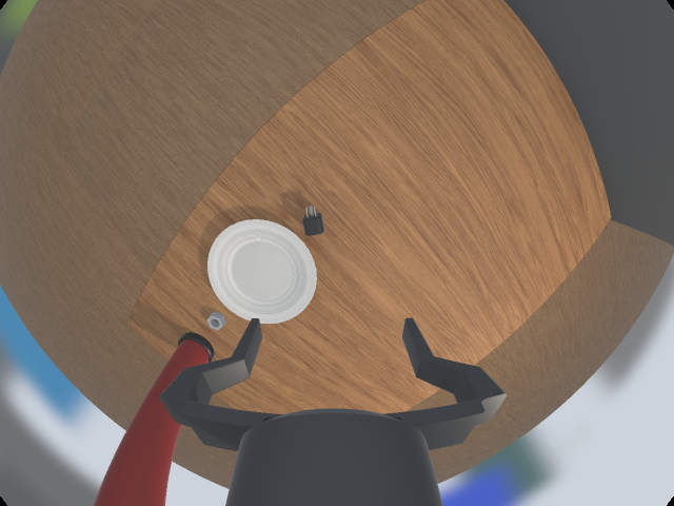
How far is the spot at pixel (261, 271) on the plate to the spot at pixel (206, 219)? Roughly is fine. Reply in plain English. I'd say 14 cm.
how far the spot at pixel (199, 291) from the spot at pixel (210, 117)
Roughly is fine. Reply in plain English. Estimated: 115 cm.
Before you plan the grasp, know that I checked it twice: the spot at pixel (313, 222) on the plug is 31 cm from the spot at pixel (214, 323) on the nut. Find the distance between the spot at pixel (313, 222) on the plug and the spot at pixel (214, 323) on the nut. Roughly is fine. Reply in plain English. That's given as 31 cm.
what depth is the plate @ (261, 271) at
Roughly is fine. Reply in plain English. 46 cm.
